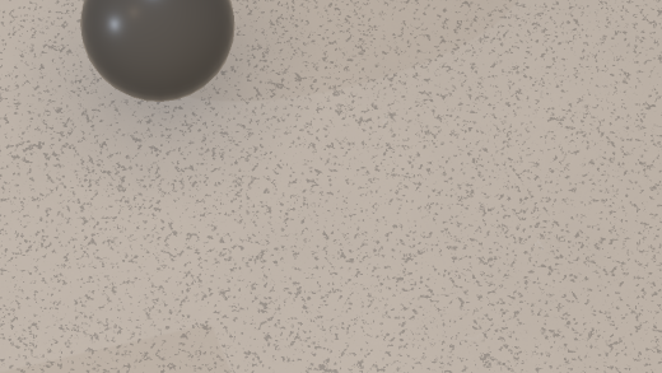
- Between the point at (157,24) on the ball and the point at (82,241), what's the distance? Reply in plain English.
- approx 8.4 cm
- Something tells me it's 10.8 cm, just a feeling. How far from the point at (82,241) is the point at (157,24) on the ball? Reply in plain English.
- Estimated: 8.4 cm.
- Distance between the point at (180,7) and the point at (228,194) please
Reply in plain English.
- It comes to 7.2 cm.
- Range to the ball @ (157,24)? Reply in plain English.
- Its depth is about 89.2 cm.
